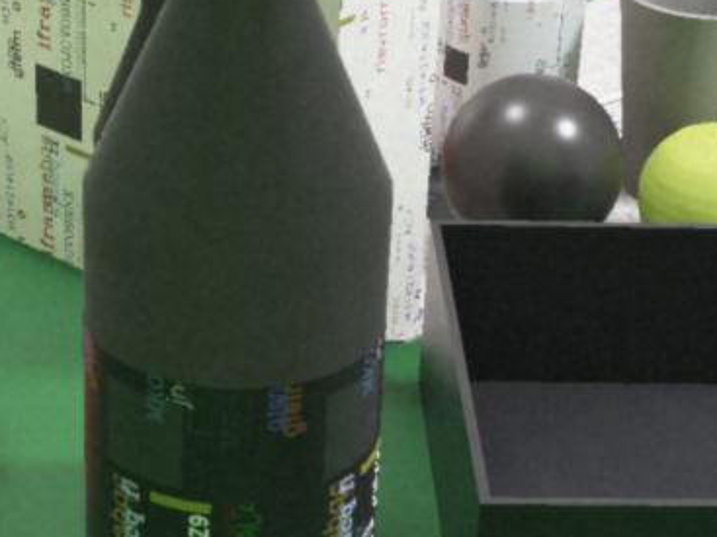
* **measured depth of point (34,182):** 0.9 meters.
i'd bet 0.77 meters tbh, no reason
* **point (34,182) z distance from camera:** 0.9 meters.
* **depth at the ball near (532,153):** 0.88 meters.
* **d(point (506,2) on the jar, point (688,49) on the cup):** 0.08 meters.
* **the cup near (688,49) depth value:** 0.92 meters.
